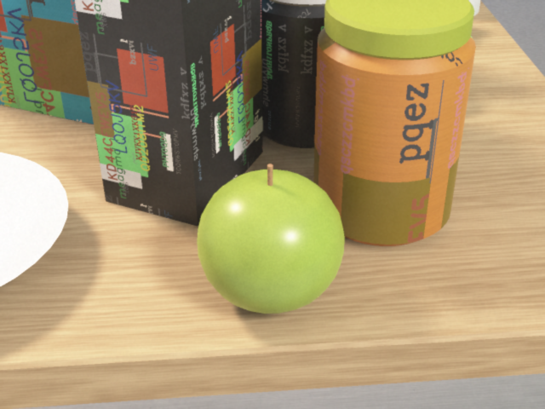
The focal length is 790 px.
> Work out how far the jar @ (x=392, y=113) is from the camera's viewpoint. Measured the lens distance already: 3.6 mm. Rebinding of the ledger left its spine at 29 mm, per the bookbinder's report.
About 372 mm, going by the photo. Is 3.6 mm a typo?
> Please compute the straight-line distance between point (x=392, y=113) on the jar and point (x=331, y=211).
56 mm
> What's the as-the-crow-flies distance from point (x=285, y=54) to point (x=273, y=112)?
41 mm
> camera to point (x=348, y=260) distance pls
415 mm
